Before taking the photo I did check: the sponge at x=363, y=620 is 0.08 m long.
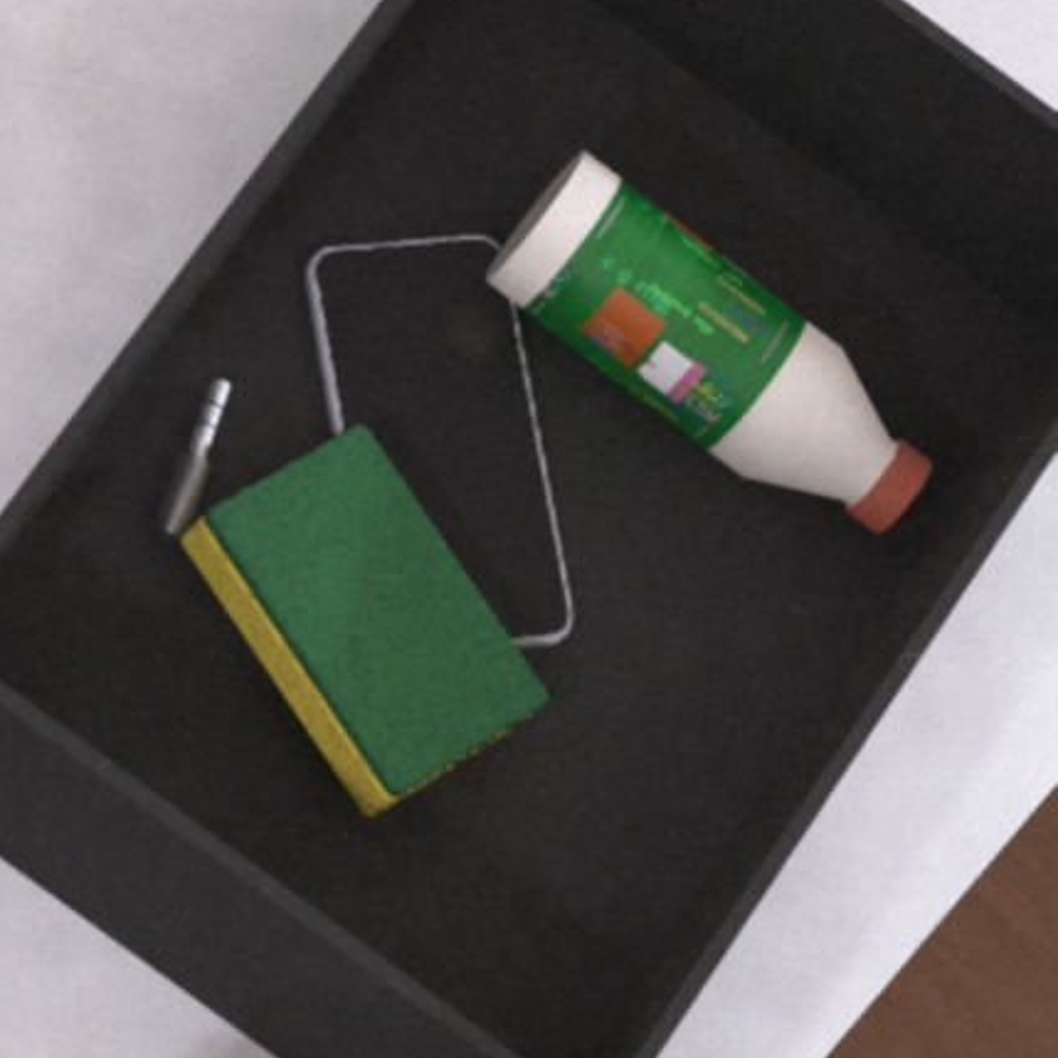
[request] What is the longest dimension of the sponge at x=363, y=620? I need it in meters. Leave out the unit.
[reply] 0.08
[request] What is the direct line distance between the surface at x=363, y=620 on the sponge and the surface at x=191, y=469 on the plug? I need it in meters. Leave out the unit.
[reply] 0.06
